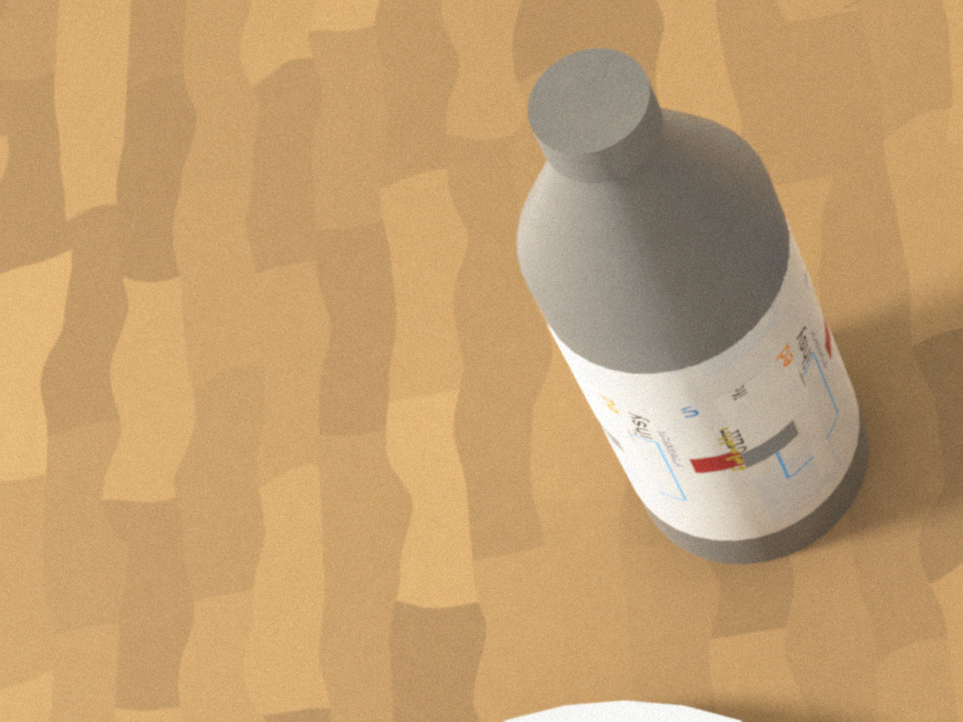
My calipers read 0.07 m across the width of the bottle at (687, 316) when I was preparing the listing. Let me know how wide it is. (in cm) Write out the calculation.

Real size ≈ 7.0 cm (as stated)
Answer: 7.0 cm
